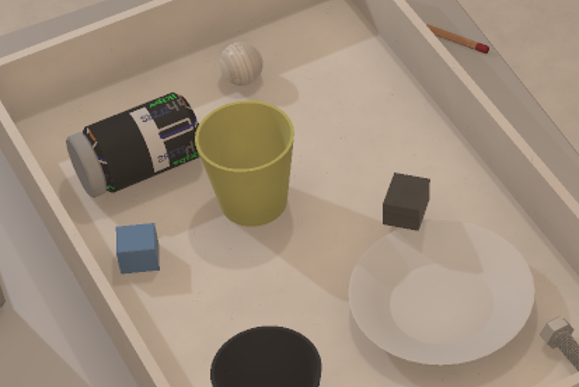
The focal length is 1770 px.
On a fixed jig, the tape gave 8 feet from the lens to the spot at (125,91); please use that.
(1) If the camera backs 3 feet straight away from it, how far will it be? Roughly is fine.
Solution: 11 feet
